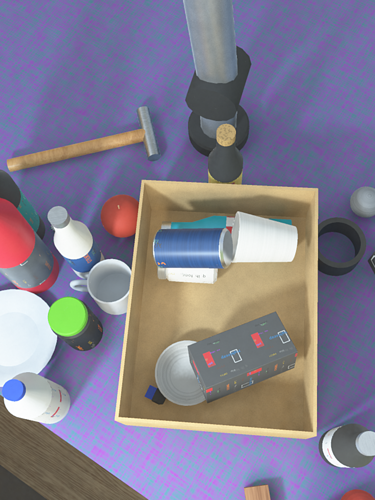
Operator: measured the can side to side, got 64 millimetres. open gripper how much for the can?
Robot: 64 millimetres.
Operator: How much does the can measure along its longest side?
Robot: Approx. 133 millimetres.
